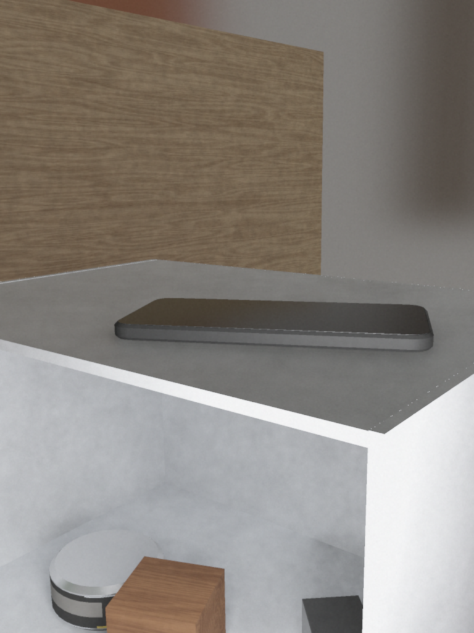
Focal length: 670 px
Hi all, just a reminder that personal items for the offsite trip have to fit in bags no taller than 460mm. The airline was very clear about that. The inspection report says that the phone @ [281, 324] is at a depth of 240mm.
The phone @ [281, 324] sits 240mm from the camera.
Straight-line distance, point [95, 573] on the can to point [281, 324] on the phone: 193mm.
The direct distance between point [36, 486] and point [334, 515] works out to 186mm.
